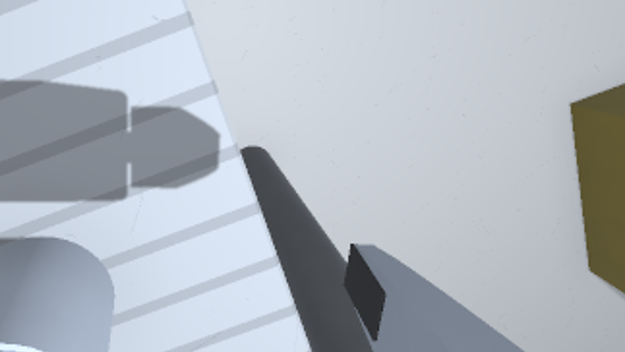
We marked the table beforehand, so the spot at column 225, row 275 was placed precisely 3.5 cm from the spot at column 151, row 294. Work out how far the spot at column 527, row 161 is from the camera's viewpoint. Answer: 103.7 cm
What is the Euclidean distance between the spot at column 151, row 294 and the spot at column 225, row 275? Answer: 3.5 cm
